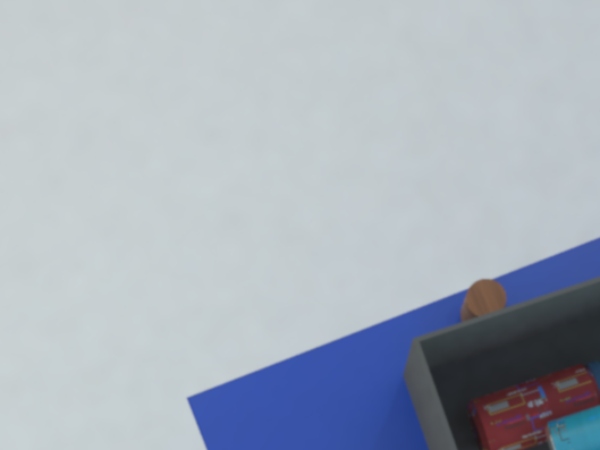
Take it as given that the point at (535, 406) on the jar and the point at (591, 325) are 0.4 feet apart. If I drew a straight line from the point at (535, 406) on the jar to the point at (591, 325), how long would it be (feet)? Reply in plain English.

From what you told me, 0.4 feet.

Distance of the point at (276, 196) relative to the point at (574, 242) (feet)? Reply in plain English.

It comes to 1.3 feet.

